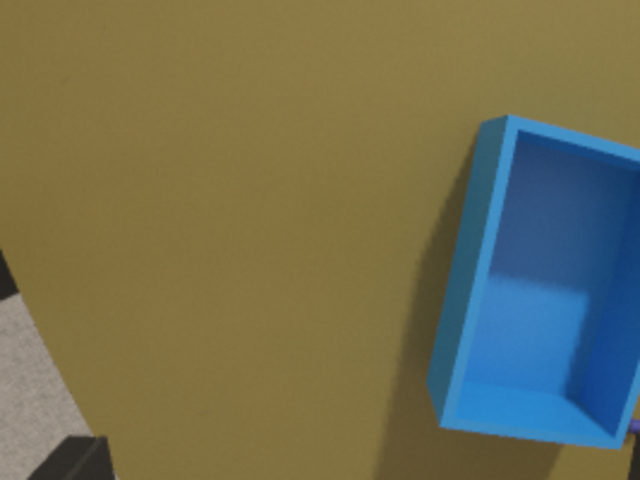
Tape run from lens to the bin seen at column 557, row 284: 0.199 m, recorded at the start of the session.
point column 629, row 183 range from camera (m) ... 0.193
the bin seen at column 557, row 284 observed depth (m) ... 0.199
